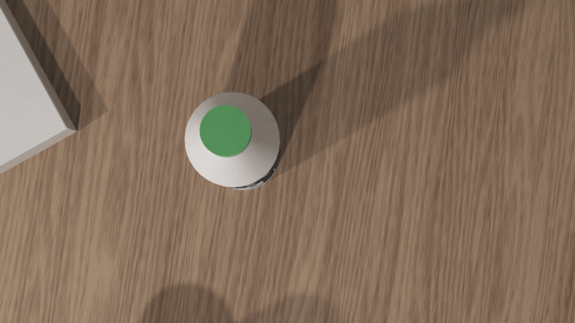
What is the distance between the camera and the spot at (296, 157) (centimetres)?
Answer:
60.1 cm
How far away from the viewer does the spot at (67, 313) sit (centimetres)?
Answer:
59.3 cm
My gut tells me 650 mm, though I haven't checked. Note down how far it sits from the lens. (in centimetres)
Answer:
59.3 cm
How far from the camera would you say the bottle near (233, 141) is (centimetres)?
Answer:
41.8 cm
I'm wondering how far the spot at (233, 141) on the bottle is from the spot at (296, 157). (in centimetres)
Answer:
18.7 cm
